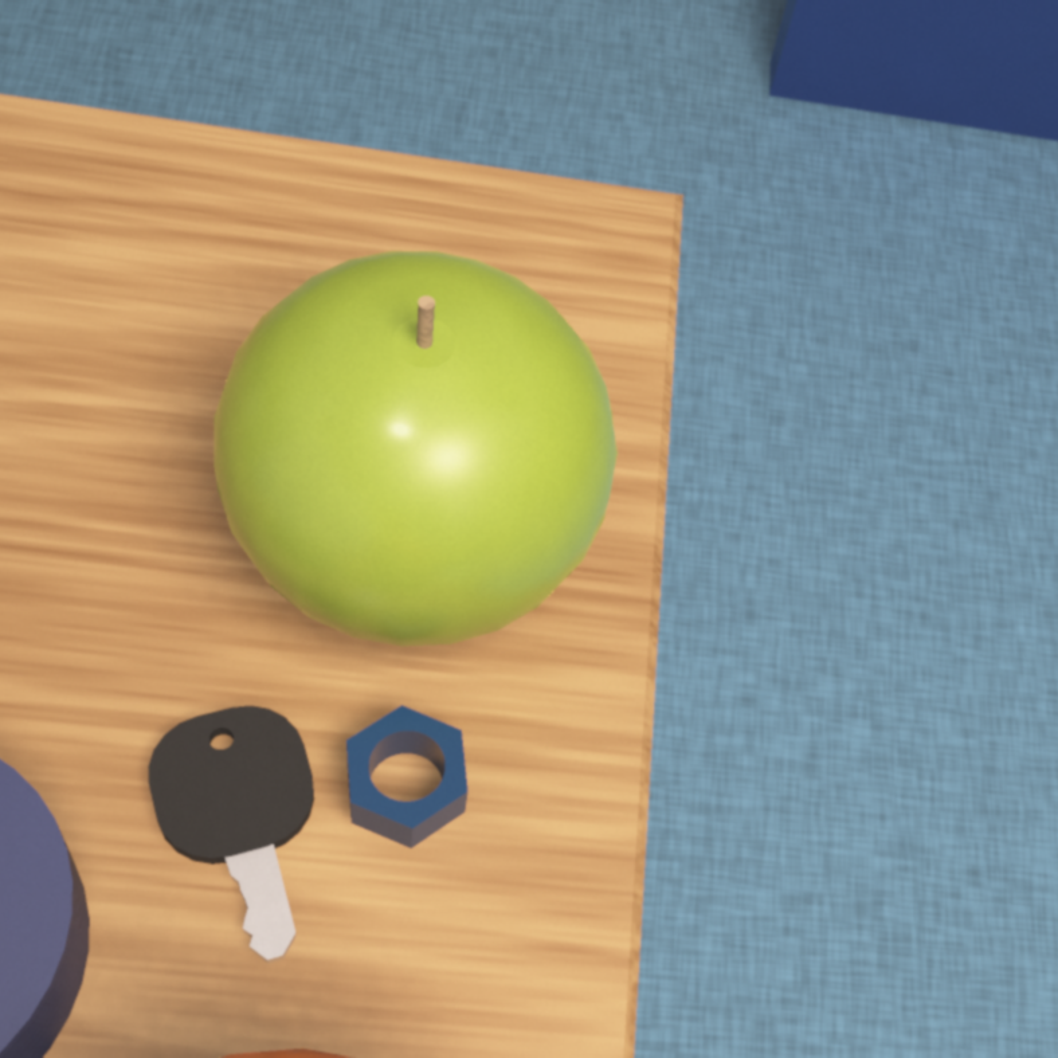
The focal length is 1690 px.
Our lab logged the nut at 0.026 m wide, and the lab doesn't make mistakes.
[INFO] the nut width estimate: 0.026 m
